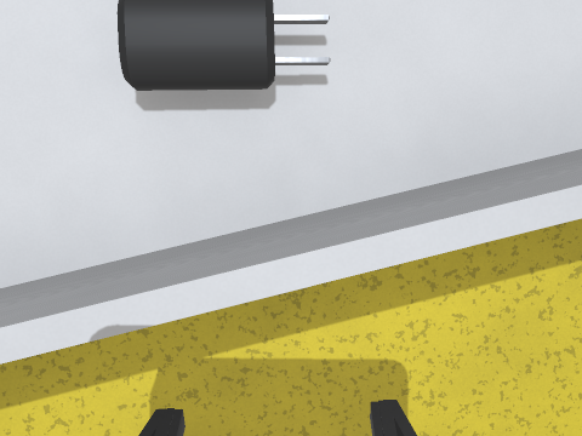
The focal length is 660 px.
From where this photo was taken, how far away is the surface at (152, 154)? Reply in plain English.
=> Estimated at 0.216 m.
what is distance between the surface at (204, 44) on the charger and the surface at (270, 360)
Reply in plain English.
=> Roughly 0.107 m.
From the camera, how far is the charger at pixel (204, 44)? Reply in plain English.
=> 0.188 m or so.
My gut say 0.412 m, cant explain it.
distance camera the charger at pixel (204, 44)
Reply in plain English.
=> About 0.188 m.
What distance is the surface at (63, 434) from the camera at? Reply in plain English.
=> Looks like 0.224 m.
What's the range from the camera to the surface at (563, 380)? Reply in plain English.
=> Its depth is about 0.233 m.
